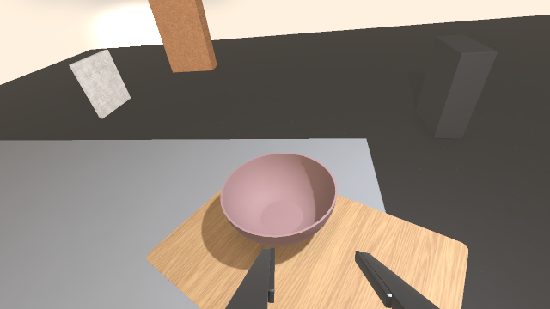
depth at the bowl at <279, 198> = 45.9 cm
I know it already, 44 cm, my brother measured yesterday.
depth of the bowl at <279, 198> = 44 cm
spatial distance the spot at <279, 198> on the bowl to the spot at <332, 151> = 17.4 cm
